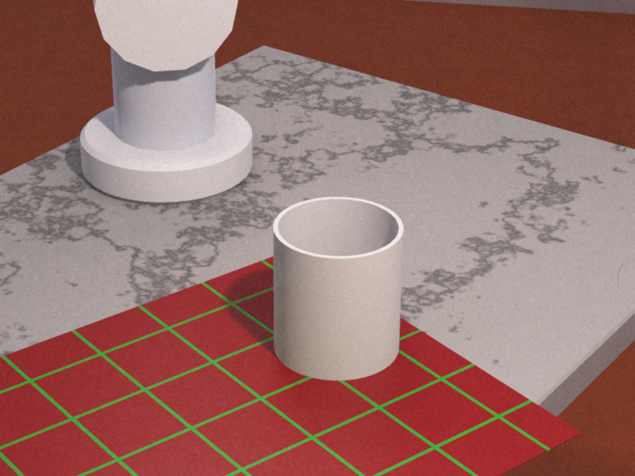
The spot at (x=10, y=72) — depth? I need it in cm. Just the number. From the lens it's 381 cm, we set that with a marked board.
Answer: 381
